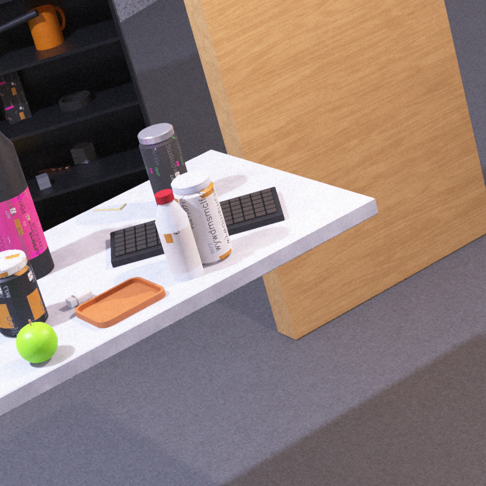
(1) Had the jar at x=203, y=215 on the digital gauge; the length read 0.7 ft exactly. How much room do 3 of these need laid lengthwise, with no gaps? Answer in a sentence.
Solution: Going by the figure you gave, it's 2.1 ft.
